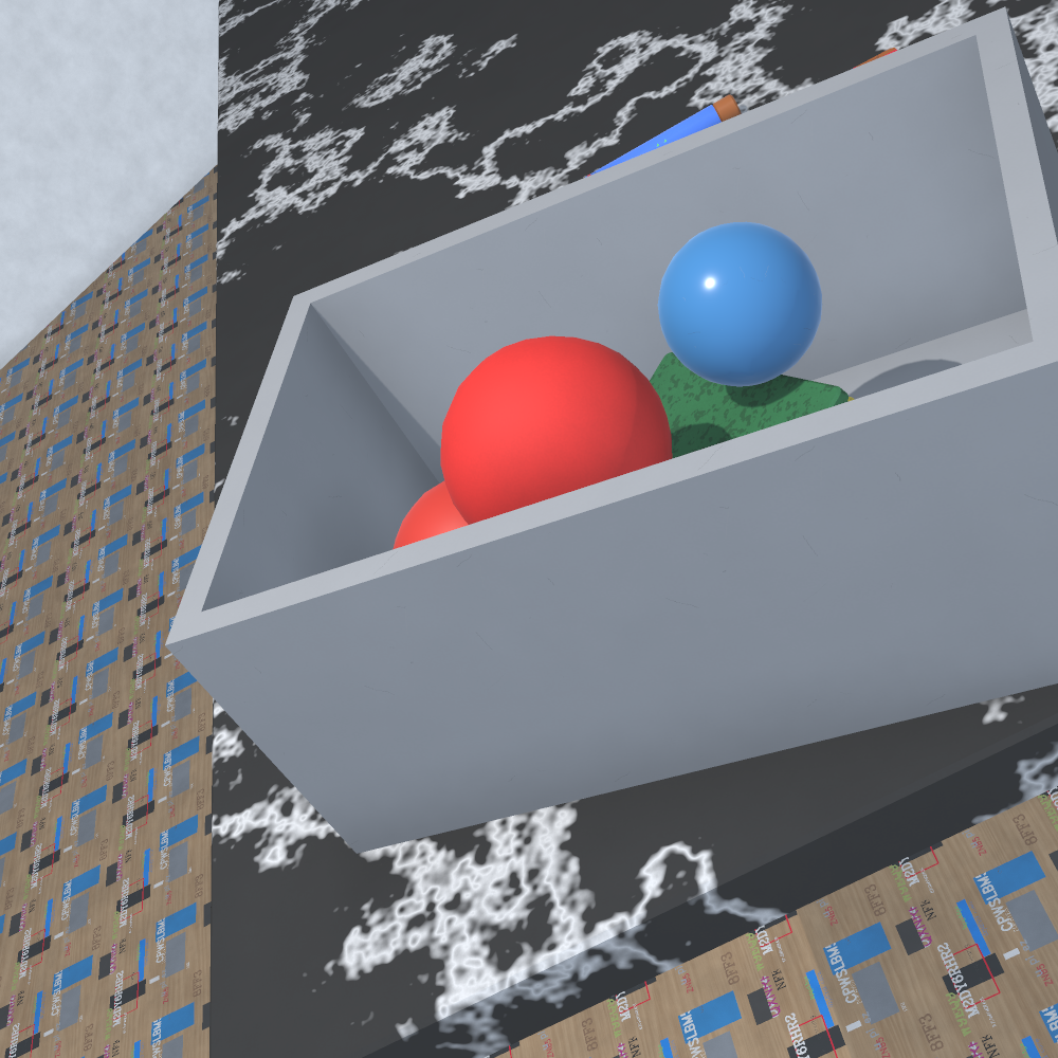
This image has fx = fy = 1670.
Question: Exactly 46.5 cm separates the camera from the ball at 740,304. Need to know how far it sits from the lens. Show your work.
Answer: Distance ≈ 46.5 cm (as stated)
Answer: 46.5 cm
